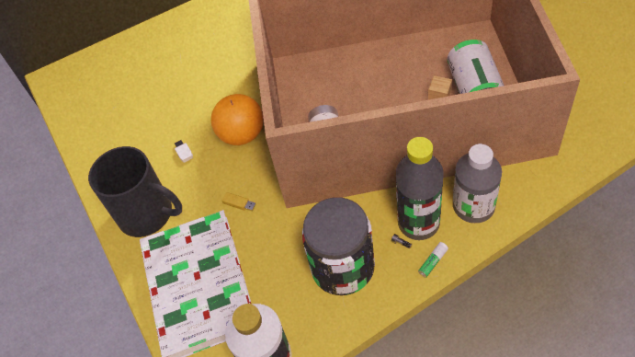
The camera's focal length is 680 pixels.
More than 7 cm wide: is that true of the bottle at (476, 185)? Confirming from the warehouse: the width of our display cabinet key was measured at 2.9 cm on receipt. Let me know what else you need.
no

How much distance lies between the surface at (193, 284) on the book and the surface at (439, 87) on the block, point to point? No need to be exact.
about 45 cm

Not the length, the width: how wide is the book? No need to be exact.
about 12 cm

